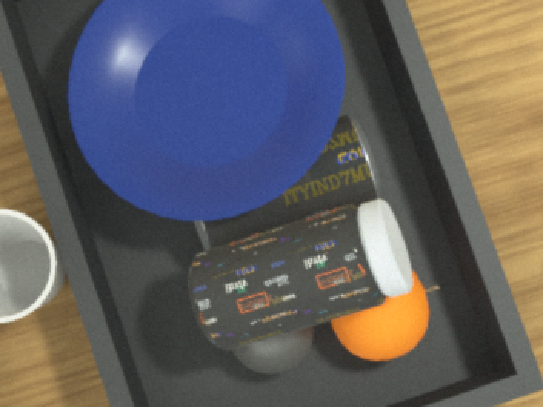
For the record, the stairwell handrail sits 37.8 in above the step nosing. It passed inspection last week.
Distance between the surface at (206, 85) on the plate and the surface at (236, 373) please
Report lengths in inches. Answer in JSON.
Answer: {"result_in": 7.8}
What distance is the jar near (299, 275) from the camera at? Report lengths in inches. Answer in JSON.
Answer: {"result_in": 25.7}
